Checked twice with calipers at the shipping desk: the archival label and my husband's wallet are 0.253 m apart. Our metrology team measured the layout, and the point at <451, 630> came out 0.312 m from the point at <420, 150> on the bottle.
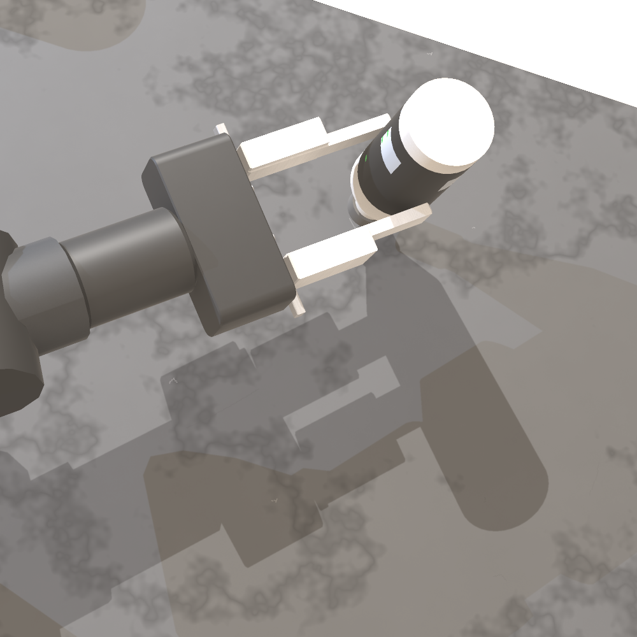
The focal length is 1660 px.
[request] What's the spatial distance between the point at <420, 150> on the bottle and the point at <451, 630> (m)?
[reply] Using the given value, 0.312 m.
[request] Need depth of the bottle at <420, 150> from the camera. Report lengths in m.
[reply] It's 0.998 m away.
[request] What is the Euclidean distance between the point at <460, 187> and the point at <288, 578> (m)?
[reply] It comes to 0.317 m.
